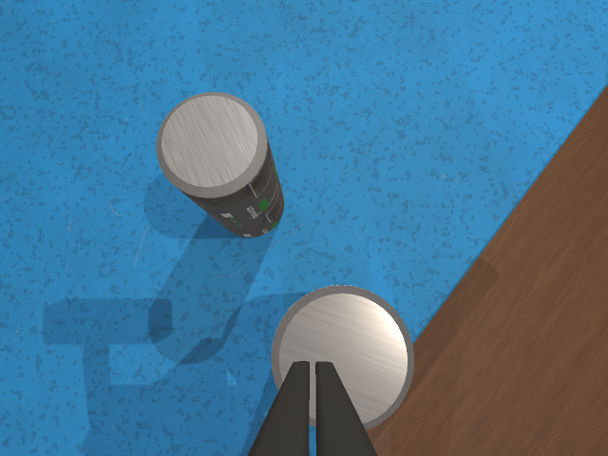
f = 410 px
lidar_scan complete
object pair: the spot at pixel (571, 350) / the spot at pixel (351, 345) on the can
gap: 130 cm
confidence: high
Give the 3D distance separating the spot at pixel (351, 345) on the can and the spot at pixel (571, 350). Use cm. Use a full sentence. Measured point to point, the spot at pixel (351, 345) on the can and the spot at pixel (571, 350) are 130 cm apart.
